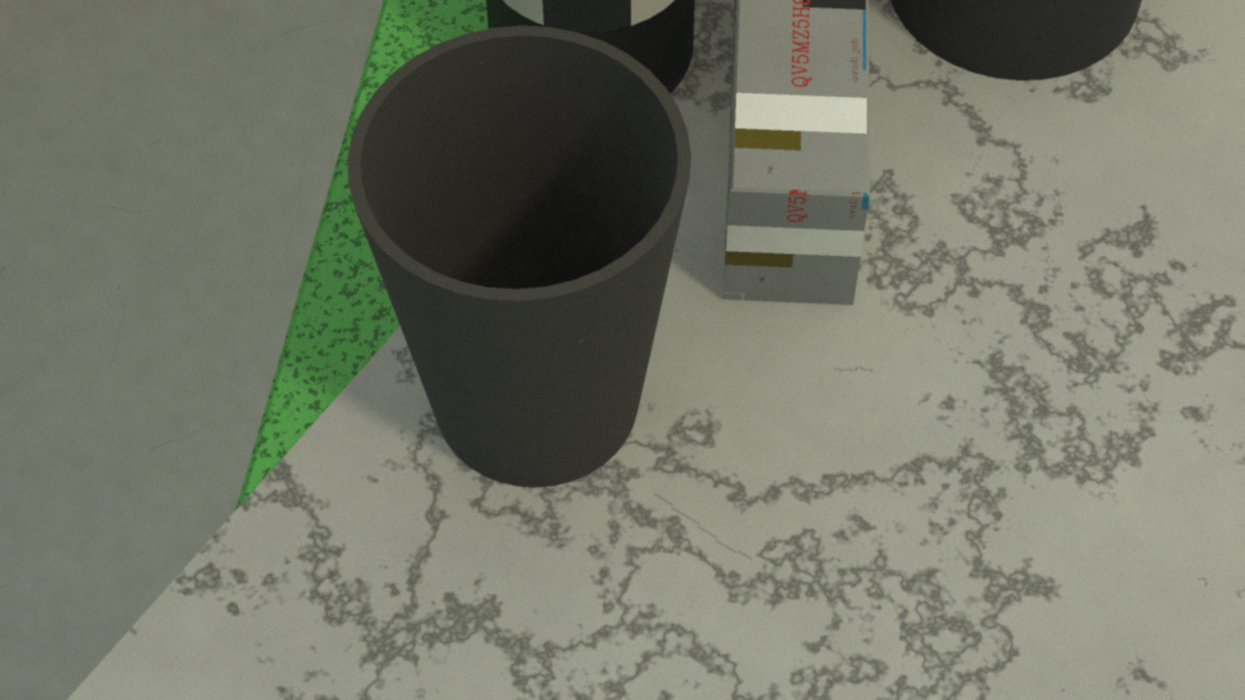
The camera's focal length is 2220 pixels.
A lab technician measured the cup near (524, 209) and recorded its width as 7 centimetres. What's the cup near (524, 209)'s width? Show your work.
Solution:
Physical span = 7.0 cm, as given
Answer: 7.0 cm
